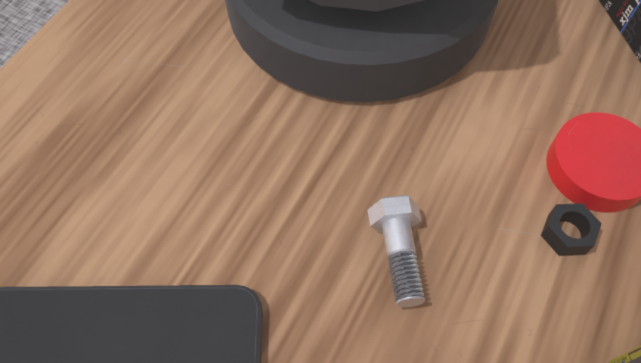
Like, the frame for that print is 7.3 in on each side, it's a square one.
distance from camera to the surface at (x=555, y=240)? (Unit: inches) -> 9.6
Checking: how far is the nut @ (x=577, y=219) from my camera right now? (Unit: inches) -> 9.9
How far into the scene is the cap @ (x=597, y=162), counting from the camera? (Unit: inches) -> 10.1
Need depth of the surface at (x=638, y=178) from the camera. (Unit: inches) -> 9.9
